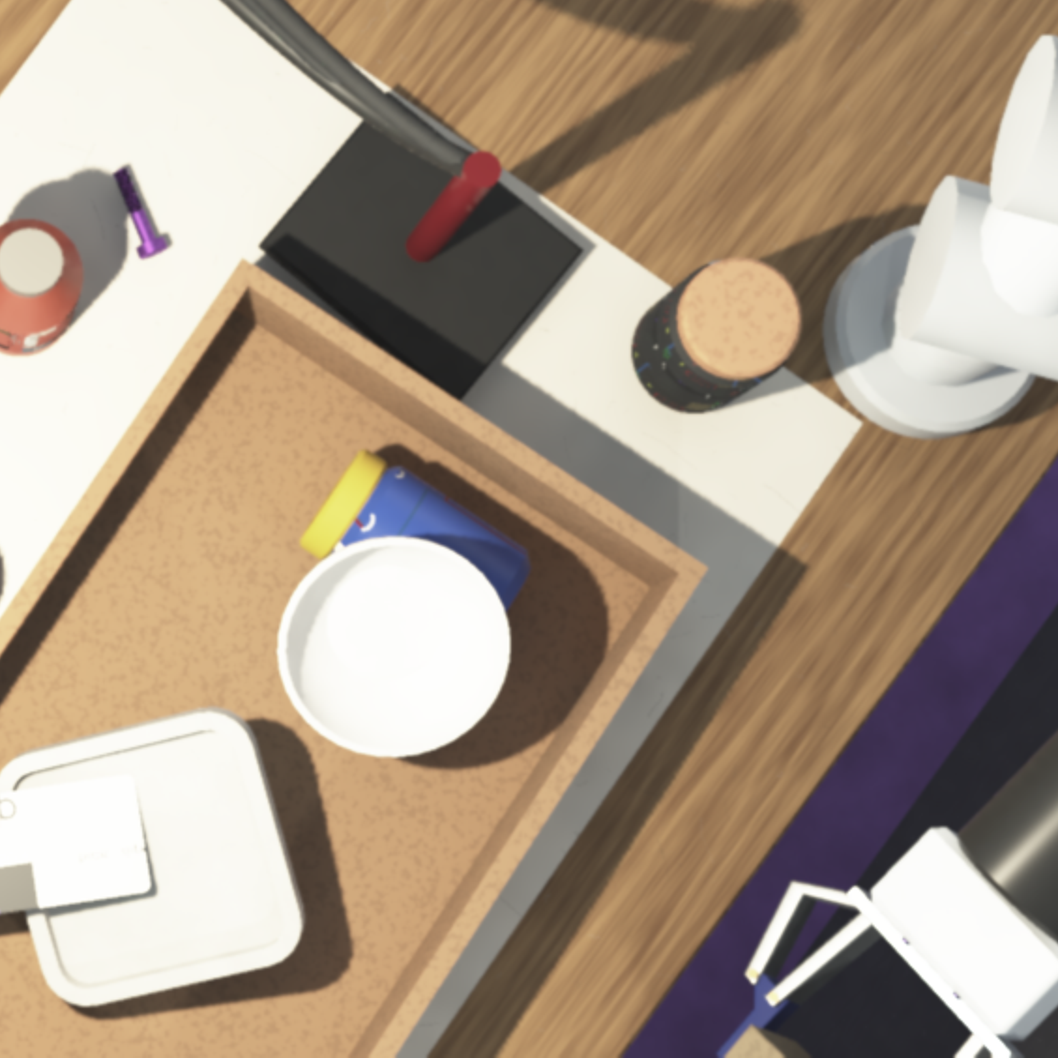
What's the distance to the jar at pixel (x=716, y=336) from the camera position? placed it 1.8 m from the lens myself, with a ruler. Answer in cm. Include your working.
Distance ~ 180.0 cm, as given
Answer: 180.0 cm
